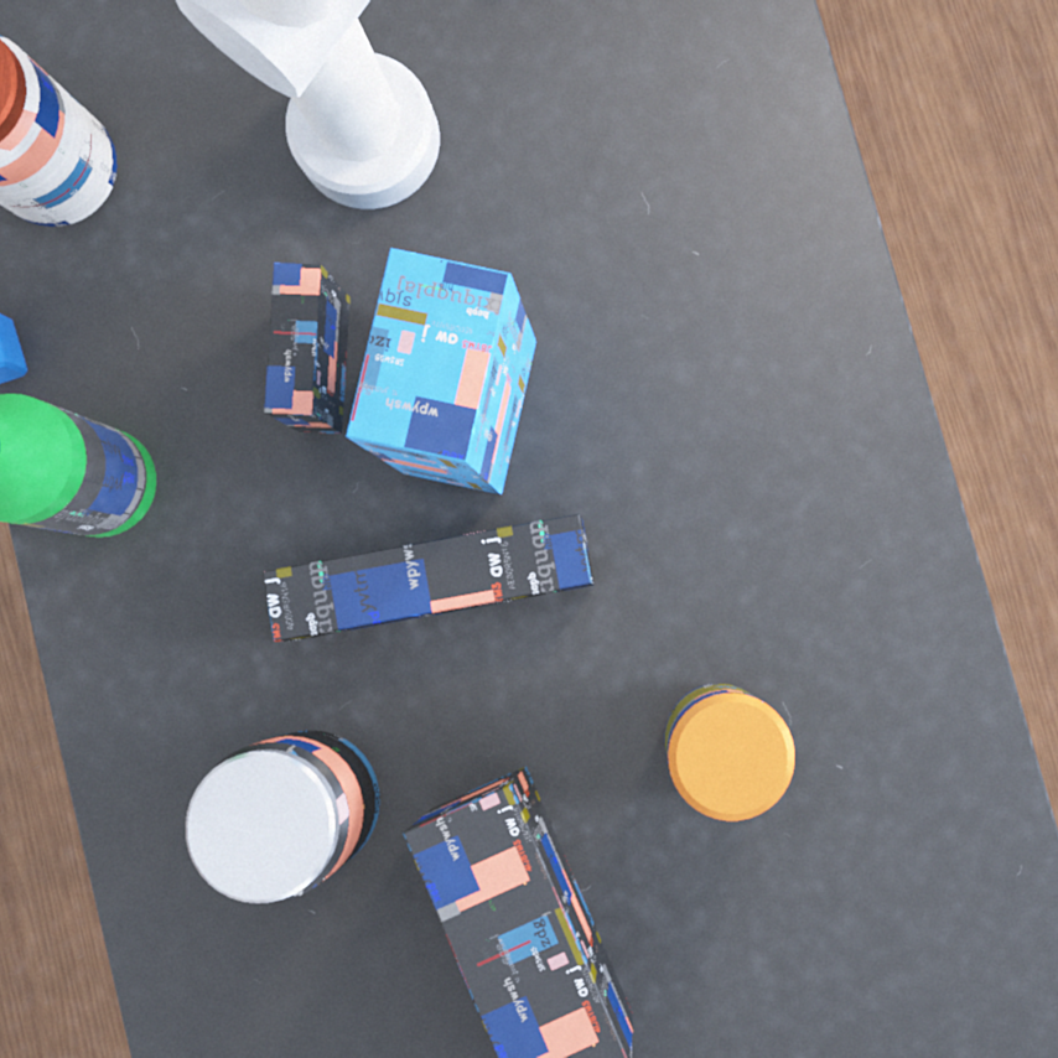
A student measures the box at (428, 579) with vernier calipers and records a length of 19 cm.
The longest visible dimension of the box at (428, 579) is 19 cm.
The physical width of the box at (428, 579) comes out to 4 cm.
